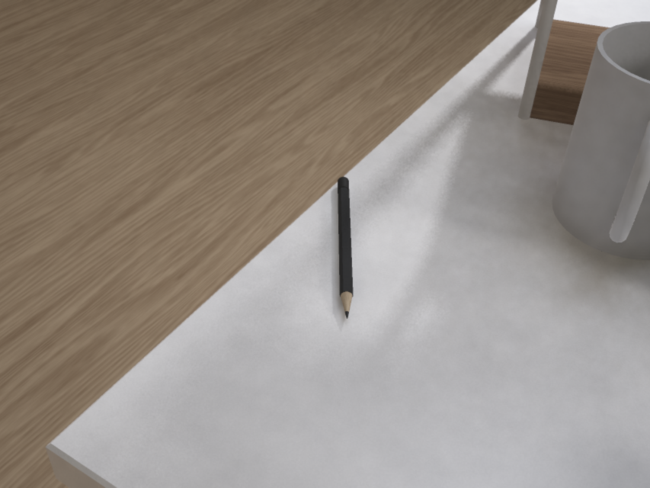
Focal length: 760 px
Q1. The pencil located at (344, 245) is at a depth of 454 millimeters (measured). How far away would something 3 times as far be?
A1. 1362 millimeters

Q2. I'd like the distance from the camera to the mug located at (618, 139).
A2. about 426 millimeters

